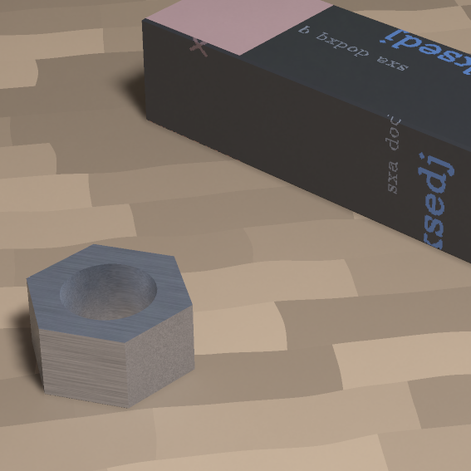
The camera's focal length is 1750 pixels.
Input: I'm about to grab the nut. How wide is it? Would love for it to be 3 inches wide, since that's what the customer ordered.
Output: Around 1.6 inches
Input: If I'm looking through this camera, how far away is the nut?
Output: Around 16.7 inches
